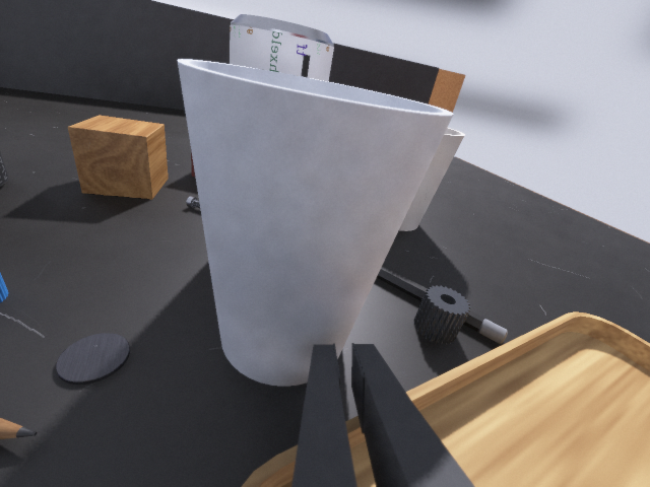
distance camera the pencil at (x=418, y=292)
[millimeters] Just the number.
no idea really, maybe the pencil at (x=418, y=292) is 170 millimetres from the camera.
198

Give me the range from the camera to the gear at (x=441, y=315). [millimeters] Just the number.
164

